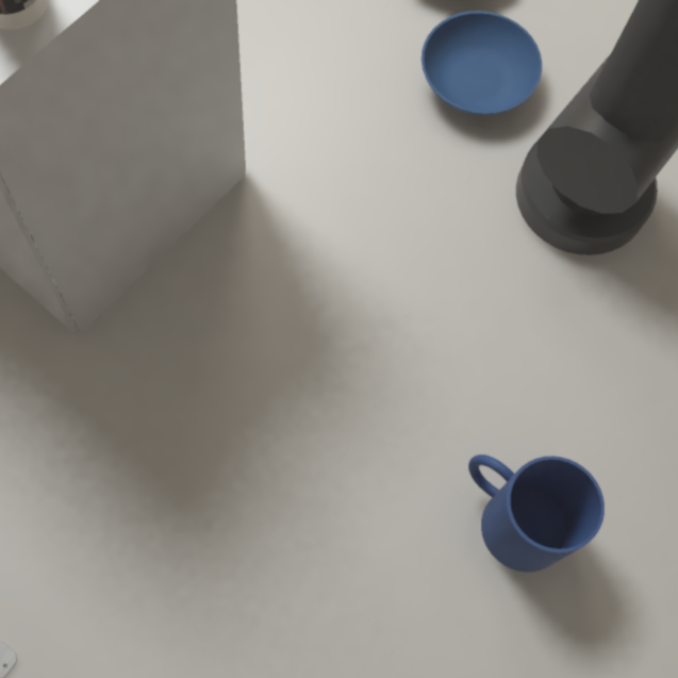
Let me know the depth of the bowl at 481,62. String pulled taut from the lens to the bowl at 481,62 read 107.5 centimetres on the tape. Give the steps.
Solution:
Depth = 107.5 cm (from the question)
No estimate is needed, so the answer is 107.5 cm.
